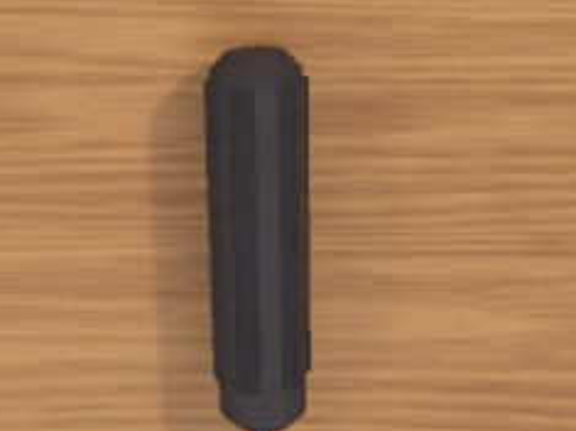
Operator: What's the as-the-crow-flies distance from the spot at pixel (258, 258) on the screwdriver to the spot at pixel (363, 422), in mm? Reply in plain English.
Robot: Just about 49 millimeters.
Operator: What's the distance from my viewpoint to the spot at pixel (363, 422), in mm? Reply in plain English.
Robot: It's roughly 240 millimeters from the lens.
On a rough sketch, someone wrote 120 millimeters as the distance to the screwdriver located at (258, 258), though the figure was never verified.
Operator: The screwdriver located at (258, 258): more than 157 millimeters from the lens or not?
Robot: Yes
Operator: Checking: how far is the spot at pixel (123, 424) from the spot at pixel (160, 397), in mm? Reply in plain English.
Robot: Close to 9 millimeters.
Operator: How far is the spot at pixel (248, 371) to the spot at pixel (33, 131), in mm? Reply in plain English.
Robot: About 58 millimeters.
